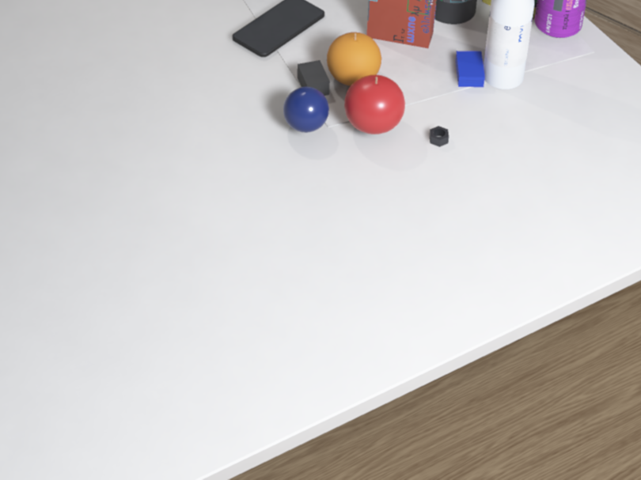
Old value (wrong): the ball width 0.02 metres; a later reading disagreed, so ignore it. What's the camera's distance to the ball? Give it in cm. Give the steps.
True size ≈ 6.2 cm
Edges: (283, 109), (328, 109)
Apparent size = 328 − 283 = 45 px
Focal length ≈ 1630 px
Depth = focal length × true size / apparent size = 1630 × 6.2 / 45 = 224.6 cm
